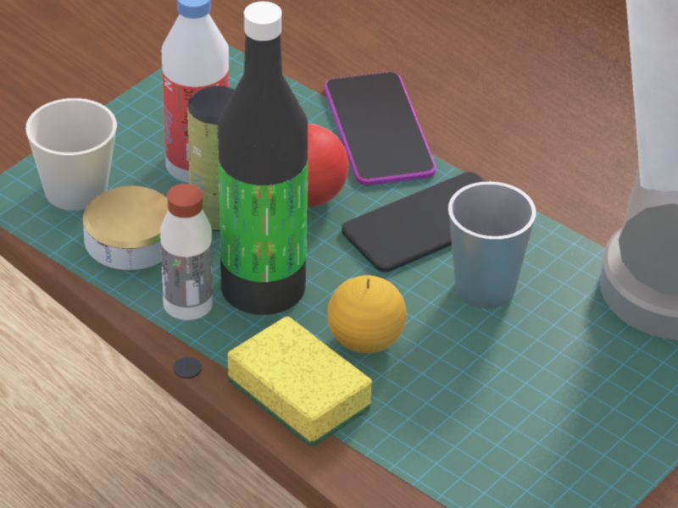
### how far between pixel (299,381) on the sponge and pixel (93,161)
It's about 0.32 metres.

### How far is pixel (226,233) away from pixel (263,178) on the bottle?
Close to 0.08 metres.

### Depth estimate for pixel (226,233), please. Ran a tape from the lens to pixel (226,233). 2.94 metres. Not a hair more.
That's 2.94 metres.

